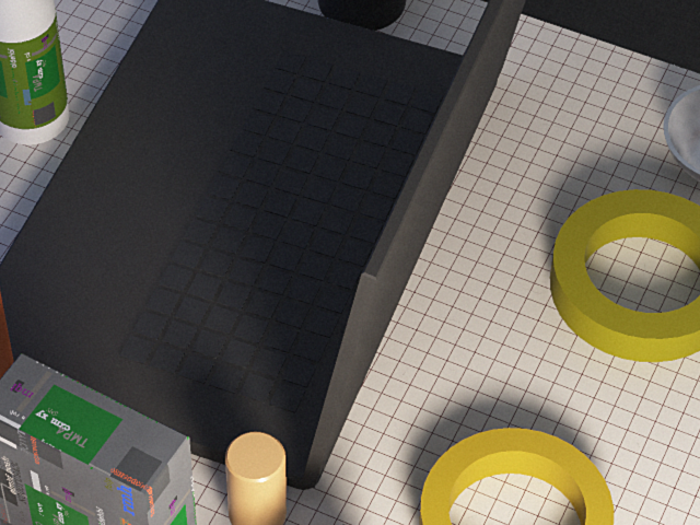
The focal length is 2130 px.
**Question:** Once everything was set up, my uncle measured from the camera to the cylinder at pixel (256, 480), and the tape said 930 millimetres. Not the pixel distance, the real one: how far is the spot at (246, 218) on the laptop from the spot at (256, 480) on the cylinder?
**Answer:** ~183 millimetres

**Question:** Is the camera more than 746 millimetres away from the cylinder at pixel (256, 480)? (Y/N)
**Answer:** Y

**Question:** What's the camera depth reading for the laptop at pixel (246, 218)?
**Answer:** ~1069 millimetres

